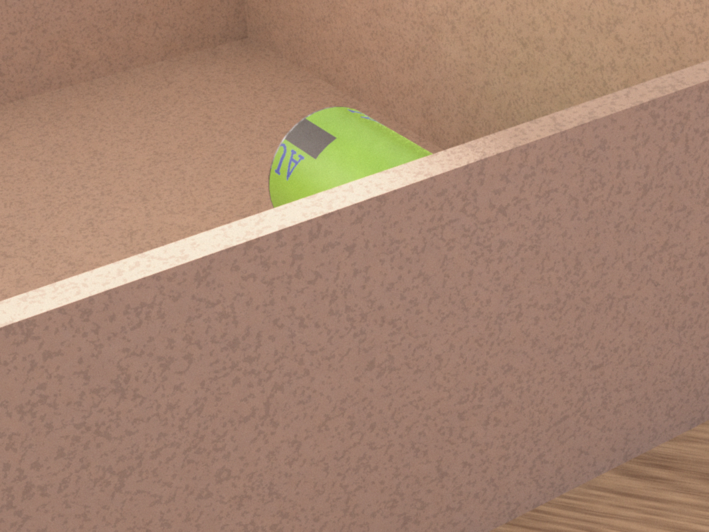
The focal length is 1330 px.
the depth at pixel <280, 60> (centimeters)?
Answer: approximately 69.9 cm
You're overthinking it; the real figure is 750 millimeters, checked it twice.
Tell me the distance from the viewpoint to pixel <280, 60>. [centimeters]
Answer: 75 cm
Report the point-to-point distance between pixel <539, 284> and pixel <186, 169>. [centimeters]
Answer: approximately 29.5 cm
